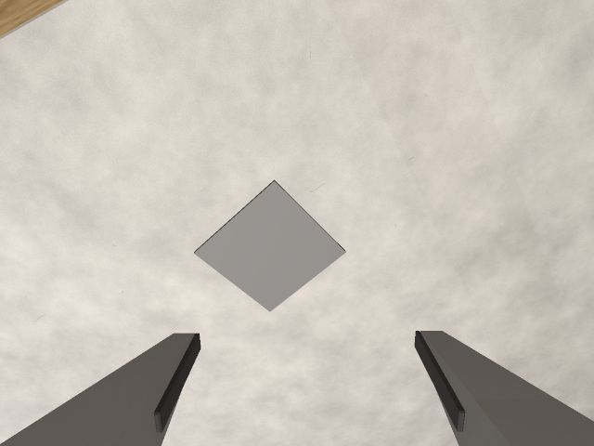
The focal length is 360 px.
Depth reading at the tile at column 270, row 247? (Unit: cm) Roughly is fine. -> 34
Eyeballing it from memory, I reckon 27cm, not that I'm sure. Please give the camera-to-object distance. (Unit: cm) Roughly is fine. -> 34
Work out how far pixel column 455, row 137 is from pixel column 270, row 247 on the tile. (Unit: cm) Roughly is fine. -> 19
